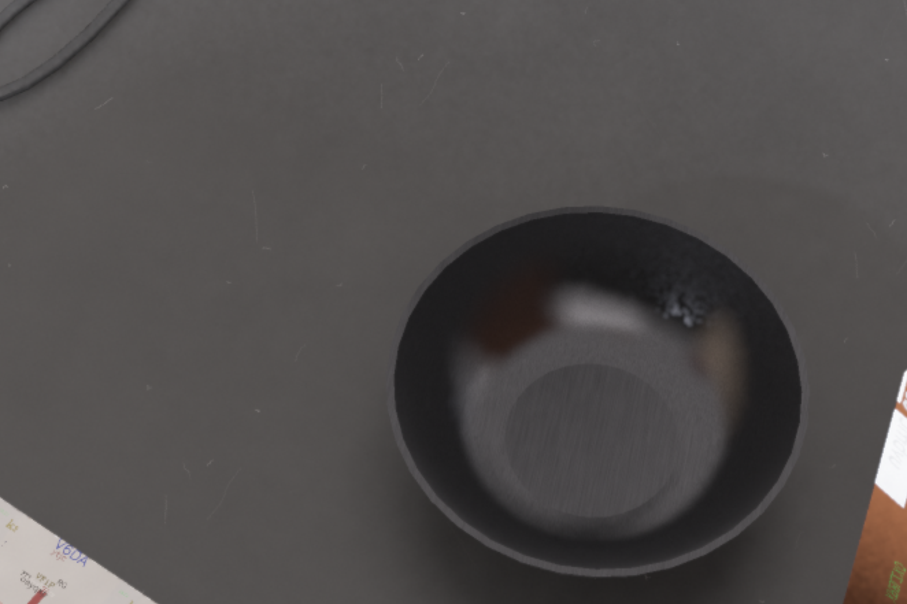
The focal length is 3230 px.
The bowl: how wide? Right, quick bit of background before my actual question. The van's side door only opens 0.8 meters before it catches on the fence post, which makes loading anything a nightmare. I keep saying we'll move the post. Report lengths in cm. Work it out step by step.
Depth ≈ 124.9 cm
Endpoints: (387, 391), (809, 391)
Span in pixels = 809 - 387 = 422 px
Physical span = depth * span in pixels / focal length = 124.9 * 422 / 3230 = 16.3 cm
